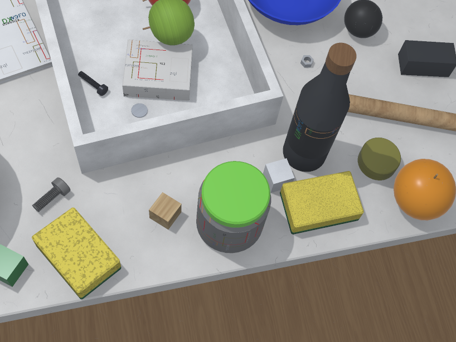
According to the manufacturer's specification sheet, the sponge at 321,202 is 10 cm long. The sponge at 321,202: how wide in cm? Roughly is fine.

~7 cm.

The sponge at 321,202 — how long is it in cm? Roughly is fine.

10 cm.

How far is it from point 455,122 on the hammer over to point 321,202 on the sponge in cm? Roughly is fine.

~24 cm.

